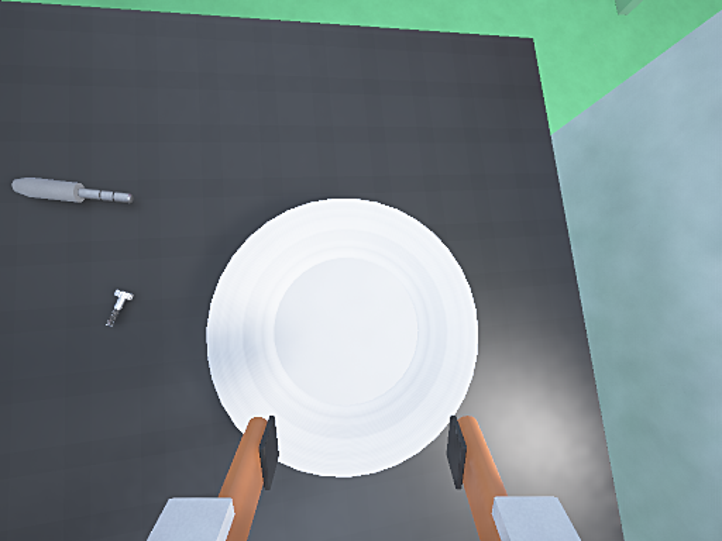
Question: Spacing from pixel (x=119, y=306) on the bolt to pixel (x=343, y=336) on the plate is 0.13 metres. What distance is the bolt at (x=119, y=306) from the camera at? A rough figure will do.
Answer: approx. 0.2 metres

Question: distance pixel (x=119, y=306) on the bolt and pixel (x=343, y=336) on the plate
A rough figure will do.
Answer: 0.13 metres

